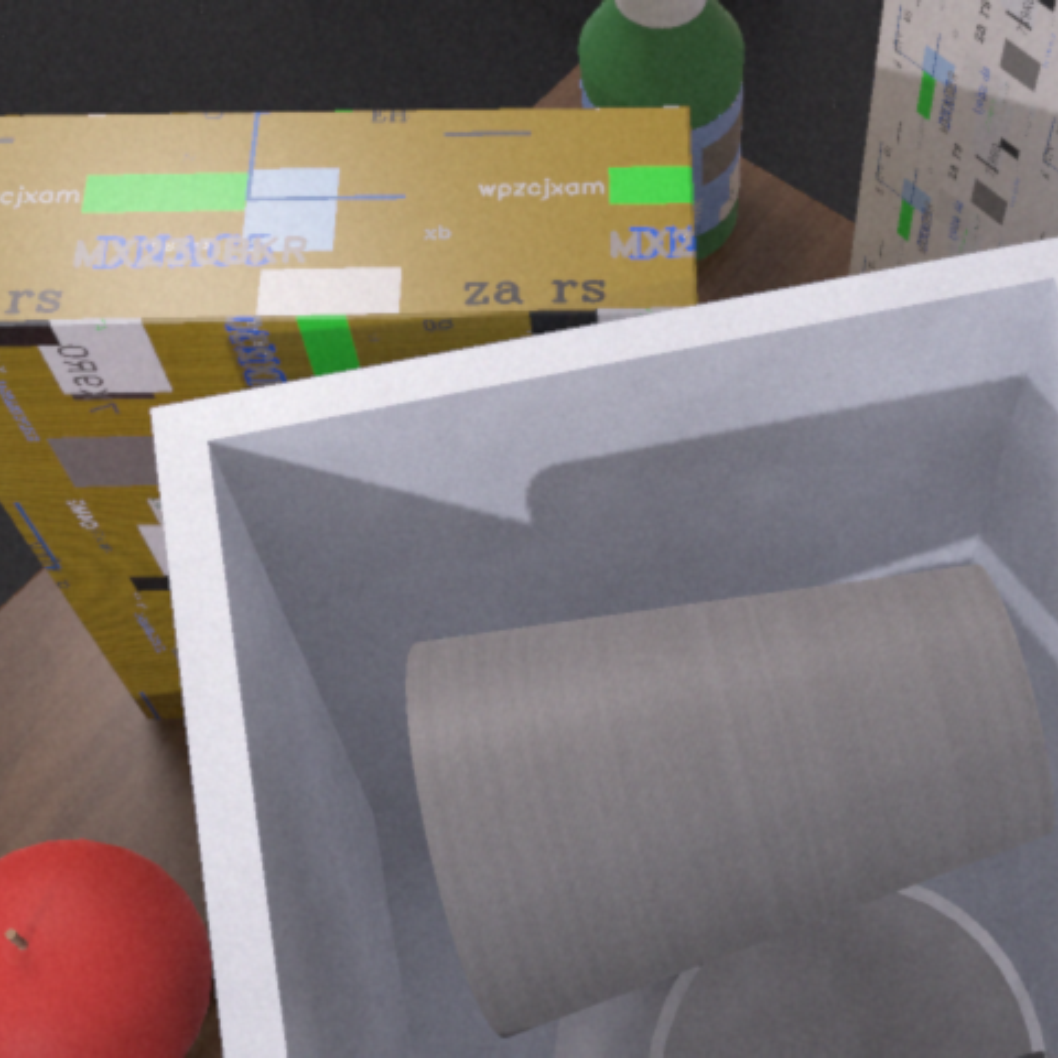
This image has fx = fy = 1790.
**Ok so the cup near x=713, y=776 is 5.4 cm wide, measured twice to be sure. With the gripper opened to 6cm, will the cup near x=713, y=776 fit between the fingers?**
Yep.

